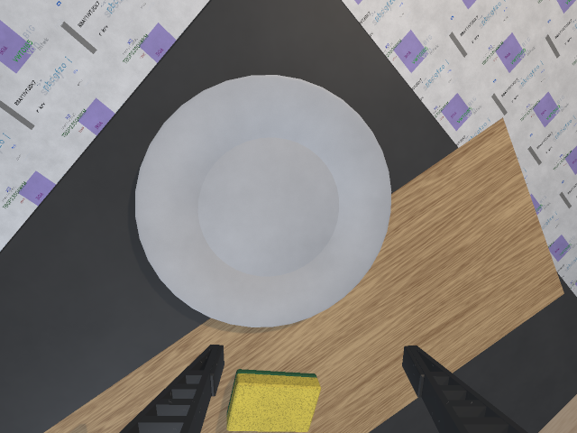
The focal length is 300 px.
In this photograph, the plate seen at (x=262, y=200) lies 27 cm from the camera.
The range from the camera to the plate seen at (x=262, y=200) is 27 cm.
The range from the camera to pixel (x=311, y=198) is 27.8 cm.
